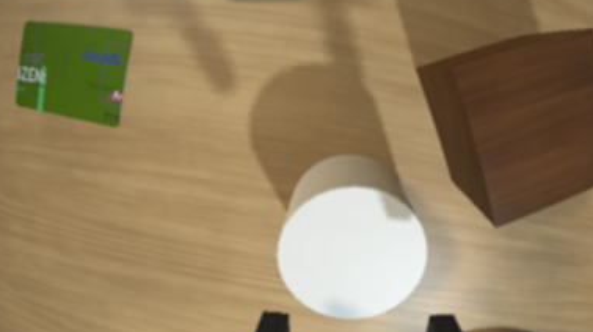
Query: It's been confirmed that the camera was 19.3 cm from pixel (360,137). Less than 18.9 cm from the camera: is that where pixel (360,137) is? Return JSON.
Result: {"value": false}
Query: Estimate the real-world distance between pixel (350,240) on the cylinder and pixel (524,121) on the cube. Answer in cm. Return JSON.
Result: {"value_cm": 8.2}
